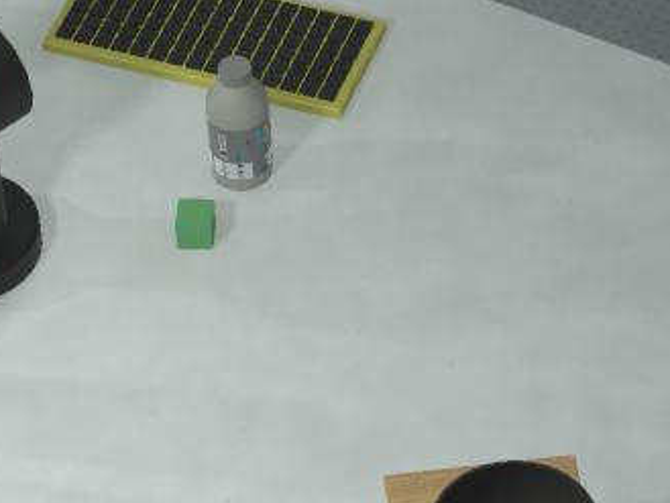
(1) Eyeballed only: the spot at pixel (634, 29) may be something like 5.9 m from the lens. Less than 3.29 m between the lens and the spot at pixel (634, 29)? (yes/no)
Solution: no
